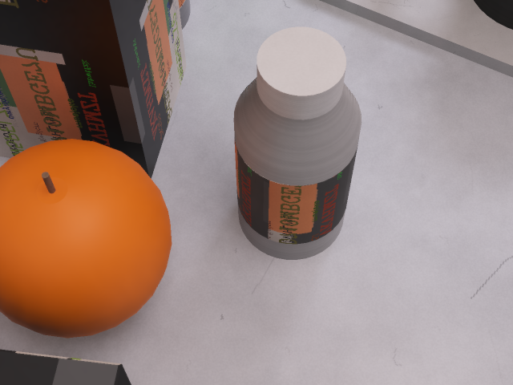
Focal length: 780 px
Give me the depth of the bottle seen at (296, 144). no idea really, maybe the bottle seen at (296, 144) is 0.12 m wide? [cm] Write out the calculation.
Physical span ~ 4.5 cm
Edges: (235, 143), (357, 143)
Span in the image = 357 - 235 = 122 px
Distance = focal length * physical span / span in the image = 780 * 4.5 / 122 = 28.8 cm
